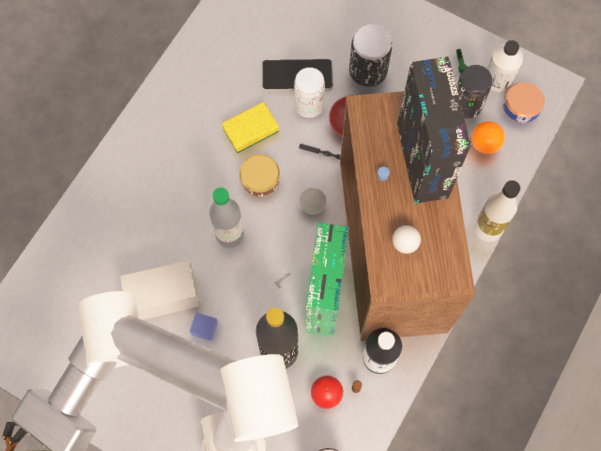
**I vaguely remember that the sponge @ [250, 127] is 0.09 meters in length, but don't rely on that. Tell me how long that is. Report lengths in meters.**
around 0.11 meters

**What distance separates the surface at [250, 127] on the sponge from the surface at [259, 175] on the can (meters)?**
around 0.11 meters

